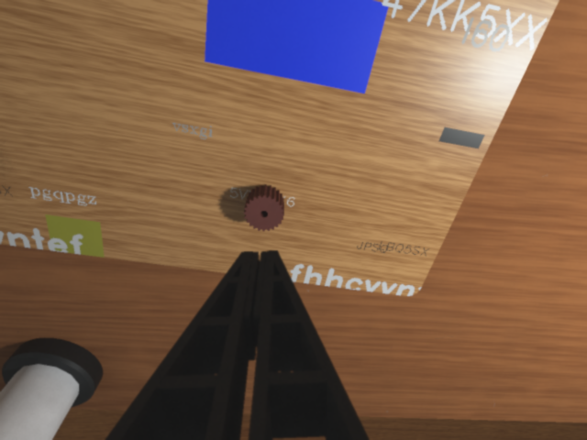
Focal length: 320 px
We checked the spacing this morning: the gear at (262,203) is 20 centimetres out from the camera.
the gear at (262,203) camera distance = 20 centimetres
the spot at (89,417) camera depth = 118.4 centimetres
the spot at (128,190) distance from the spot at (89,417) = 138.3 centimetres
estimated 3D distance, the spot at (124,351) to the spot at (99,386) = 6 centimetres
